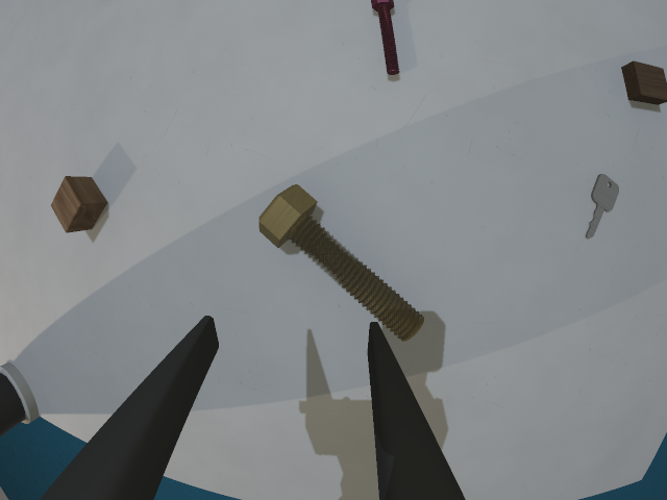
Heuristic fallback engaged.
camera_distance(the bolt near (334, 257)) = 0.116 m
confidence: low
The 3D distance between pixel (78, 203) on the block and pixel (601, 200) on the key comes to 0.368 m.
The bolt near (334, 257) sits 0.185 m from the camera.
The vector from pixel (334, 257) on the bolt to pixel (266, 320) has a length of 0.072 m.
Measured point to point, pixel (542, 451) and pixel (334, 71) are 0.329 m apart.
